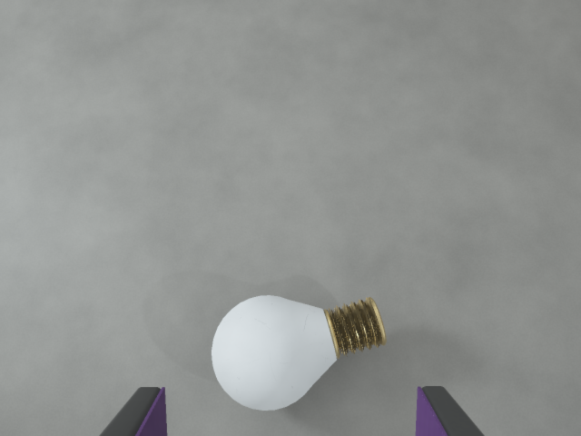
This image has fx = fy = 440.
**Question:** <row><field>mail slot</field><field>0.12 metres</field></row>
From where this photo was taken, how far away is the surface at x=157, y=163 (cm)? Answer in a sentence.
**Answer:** That's 29.3cm.

